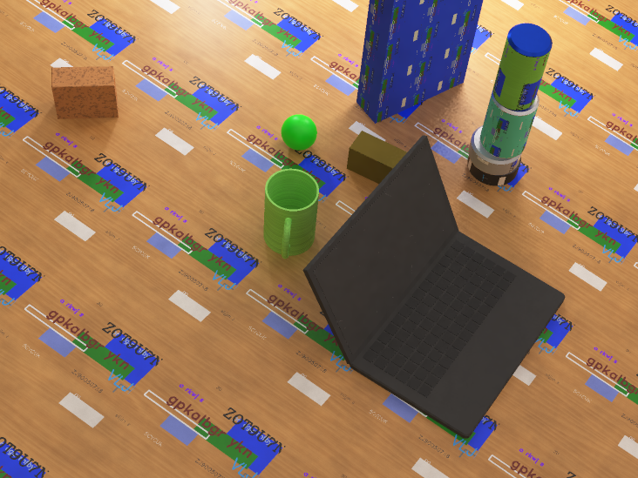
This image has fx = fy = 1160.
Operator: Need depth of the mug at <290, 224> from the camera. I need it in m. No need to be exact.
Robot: Its depth is about 1.7m.
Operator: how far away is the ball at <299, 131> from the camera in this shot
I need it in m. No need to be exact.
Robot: Around 1.8m.
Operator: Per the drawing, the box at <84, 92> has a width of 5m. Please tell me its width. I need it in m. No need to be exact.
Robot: That 5m doesn't fit this picture. I'd estimate 0.1m.
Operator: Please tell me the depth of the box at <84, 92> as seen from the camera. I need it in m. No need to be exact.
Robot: Looks like 1.8m.
